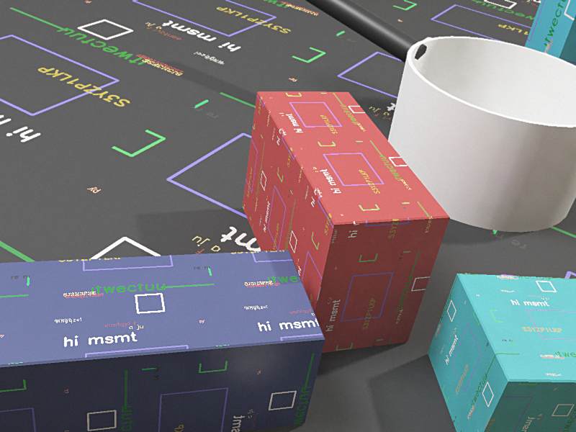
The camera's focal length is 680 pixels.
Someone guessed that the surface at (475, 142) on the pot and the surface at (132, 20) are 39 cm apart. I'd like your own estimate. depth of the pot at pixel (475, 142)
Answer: 49.9 cm from the camera.
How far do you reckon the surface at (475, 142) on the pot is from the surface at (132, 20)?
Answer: About 46.6 cm.
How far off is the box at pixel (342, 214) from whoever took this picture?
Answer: 34.9 cm or so.
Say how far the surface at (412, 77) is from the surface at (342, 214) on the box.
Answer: Close to 22.2 cm.
